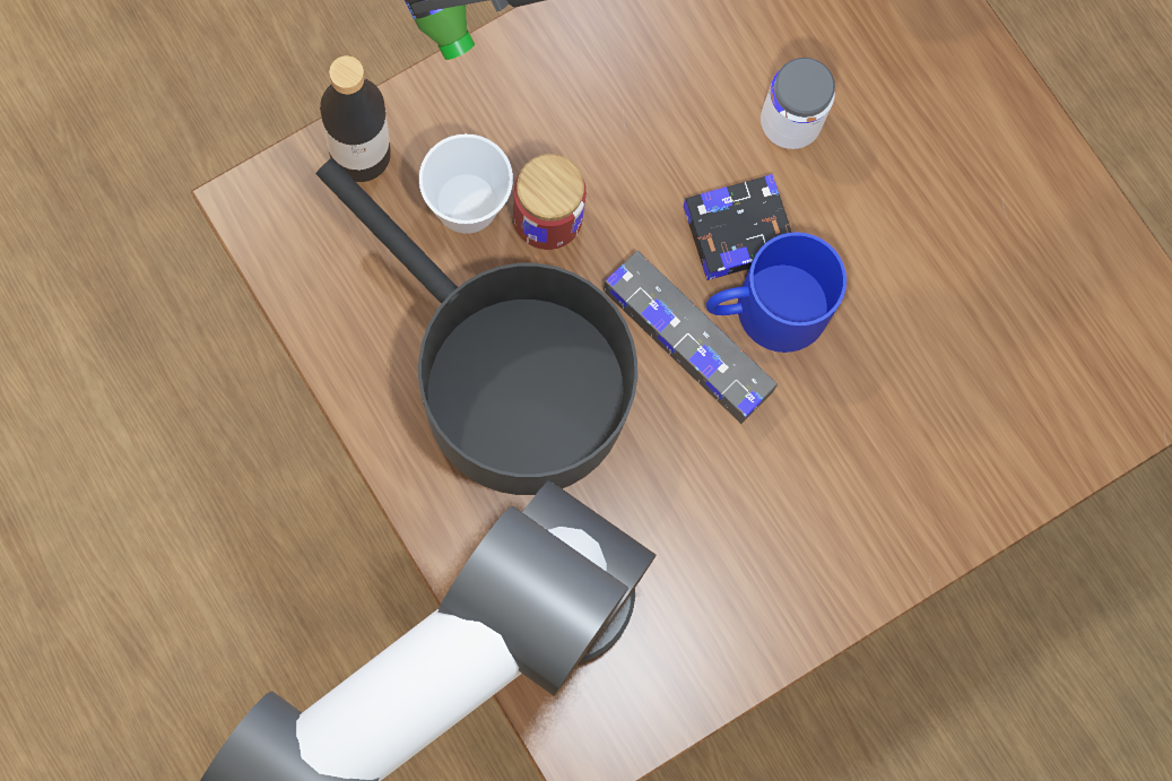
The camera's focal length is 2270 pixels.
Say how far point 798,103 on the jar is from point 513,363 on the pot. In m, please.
~0.37 meters.

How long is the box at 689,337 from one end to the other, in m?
~0.19 meters.

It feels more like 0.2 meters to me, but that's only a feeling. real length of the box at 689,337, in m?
~0.19 meters.

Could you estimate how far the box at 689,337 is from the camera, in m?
~2.15 meters.

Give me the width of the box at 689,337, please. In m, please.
~0.05 meters.

